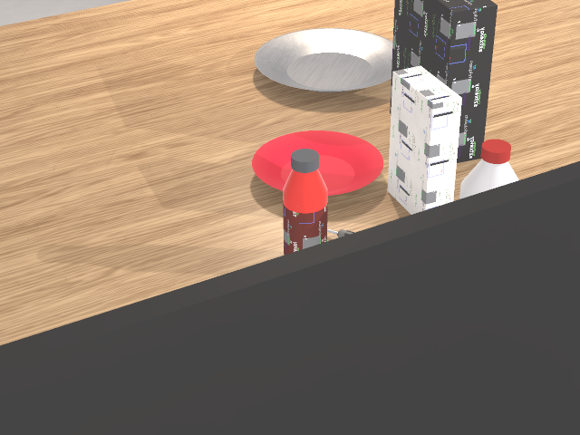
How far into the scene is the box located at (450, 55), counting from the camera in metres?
about 1.296 m

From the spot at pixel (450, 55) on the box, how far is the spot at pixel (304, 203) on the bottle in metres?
about 0.31 m

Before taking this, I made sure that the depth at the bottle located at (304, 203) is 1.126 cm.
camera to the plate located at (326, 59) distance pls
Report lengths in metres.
about 1.66 m

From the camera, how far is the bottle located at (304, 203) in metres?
About 1.126 m, going by the photo. Is 1.126 cm a typo?

